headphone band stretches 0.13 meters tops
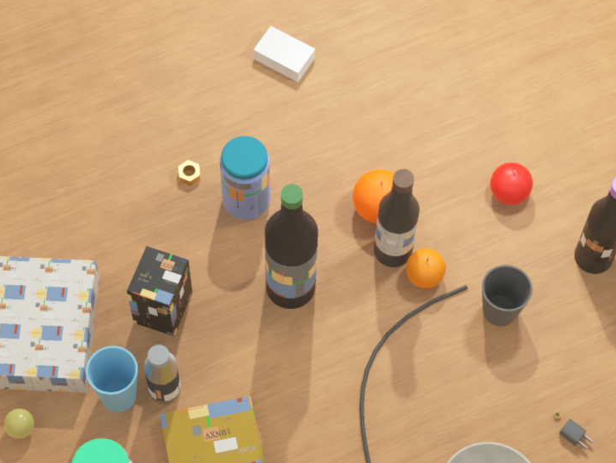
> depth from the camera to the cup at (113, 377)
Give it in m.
2.32 meters
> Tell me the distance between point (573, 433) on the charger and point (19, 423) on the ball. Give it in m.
0.8 meters
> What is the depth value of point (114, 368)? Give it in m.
2.3 meters
